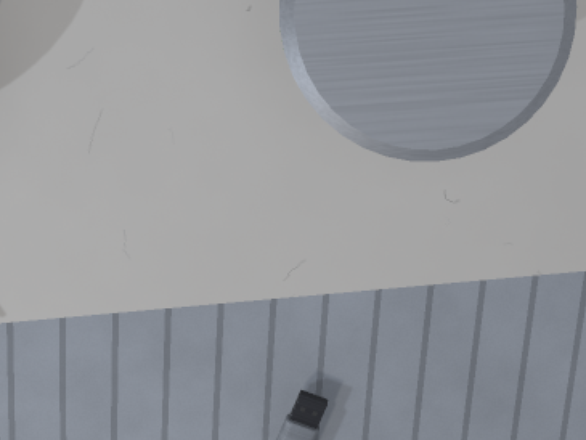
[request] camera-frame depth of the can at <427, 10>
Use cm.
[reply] ~20.9 centimetres
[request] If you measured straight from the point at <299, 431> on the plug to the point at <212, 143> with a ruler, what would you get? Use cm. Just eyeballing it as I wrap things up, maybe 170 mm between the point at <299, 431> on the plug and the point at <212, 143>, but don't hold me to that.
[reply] ~12.1 centimetres
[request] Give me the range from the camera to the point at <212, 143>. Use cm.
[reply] ~33.5 centimetres
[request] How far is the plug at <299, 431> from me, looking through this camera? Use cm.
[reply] ~36 centimetres
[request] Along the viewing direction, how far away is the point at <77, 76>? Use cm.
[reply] ~33.1 centimetres
